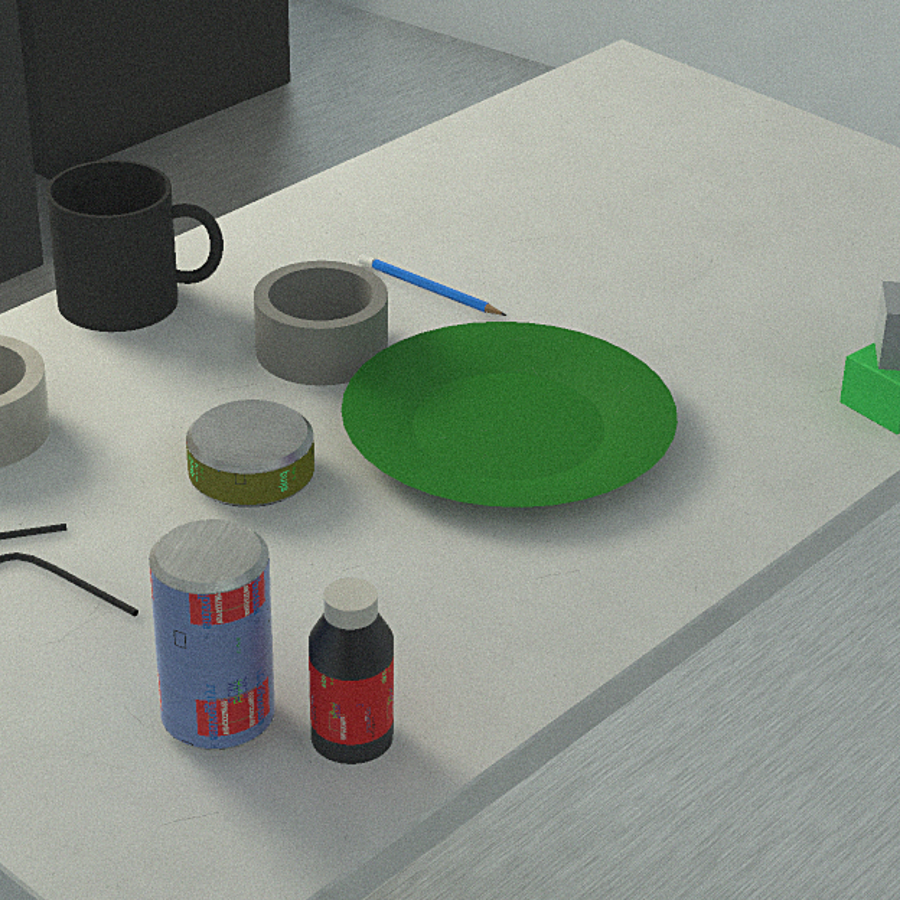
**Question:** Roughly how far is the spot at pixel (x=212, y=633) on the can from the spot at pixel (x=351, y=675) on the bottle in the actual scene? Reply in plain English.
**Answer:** It comes to 80 mm.

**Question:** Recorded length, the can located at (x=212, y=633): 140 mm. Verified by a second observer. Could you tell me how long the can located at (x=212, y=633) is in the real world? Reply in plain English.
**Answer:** It's 140 mm long.

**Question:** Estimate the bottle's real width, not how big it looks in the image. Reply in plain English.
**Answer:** 49 mm

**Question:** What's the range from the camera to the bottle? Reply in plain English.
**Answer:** 1275 mm.

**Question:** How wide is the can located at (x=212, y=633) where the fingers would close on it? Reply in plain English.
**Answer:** 68 mm wide.

